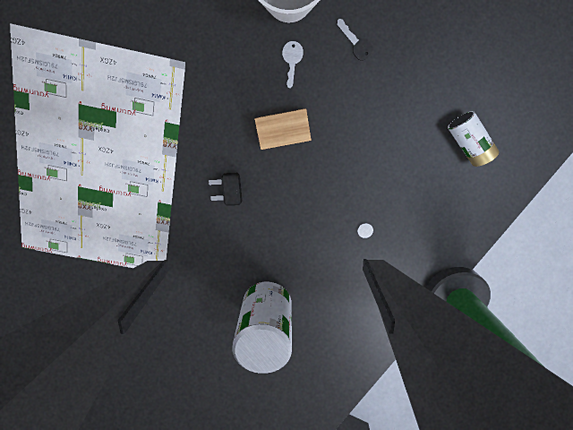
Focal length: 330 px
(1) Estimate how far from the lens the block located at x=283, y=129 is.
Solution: 15.5 inches
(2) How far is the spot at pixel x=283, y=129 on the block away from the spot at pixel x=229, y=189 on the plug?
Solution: 4.2 inches
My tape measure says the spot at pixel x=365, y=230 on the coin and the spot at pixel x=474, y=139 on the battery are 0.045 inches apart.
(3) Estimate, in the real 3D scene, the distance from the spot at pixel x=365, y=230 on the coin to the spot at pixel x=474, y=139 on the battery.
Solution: Roughly 6.9 inches. The 0.045 inches figure must have the wrong number or unit.
